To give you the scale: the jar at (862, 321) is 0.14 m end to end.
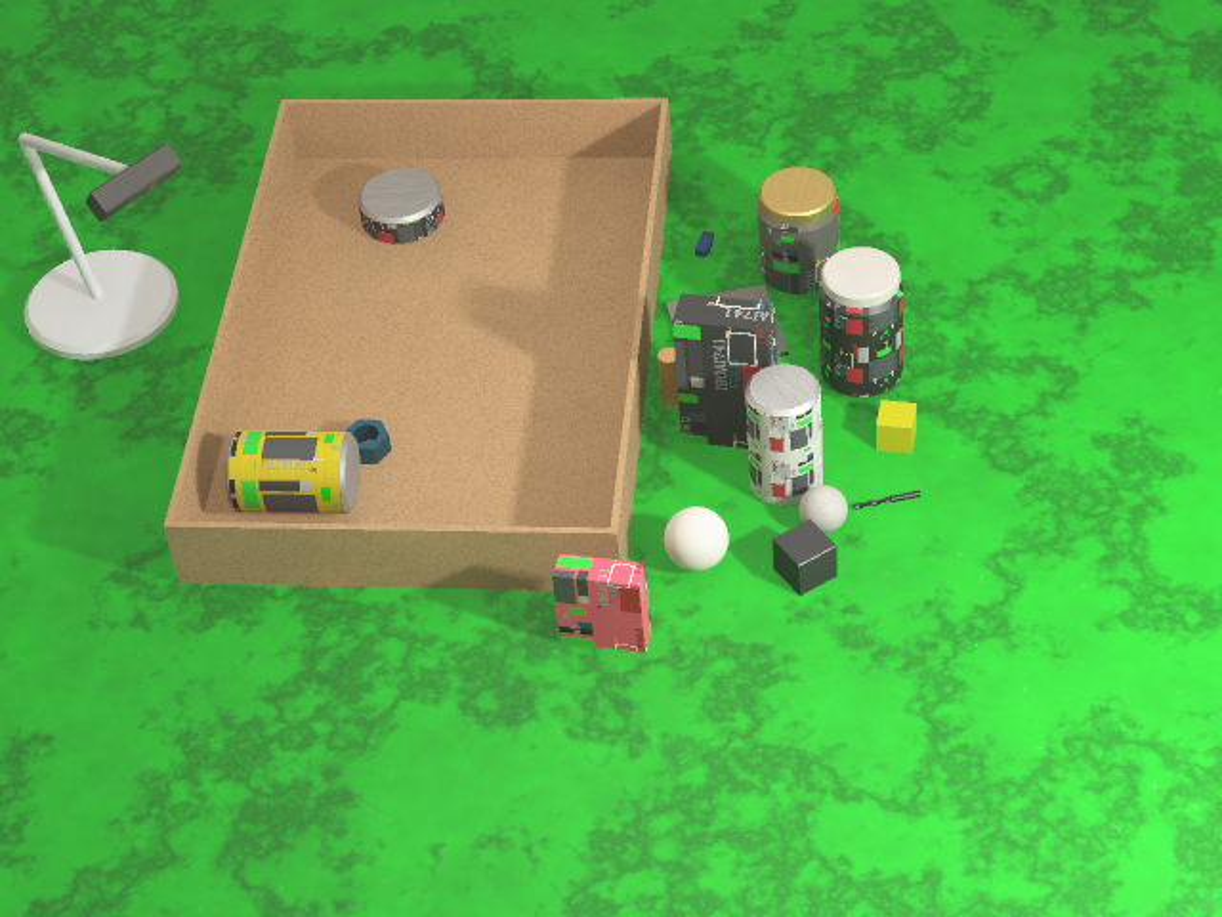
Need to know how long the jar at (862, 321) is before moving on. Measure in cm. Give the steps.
Actual size = 14.0 cm, as given
So the length is 14.0 cm.
